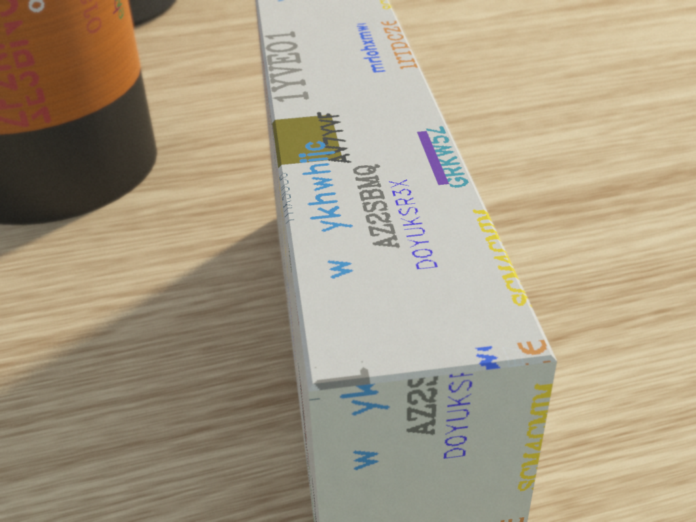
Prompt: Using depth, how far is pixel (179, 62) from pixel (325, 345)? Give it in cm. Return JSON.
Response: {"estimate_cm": 32.8}

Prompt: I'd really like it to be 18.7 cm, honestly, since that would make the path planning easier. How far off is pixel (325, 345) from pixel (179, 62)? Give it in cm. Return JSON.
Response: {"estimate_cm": 32.8}

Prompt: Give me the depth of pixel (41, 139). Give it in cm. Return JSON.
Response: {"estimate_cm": 30}

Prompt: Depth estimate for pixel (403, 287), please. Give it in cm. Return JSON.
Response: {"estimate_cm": 14.6}

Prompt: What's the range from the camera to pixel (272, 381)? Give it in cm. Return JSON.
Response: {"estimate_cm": 25.3}

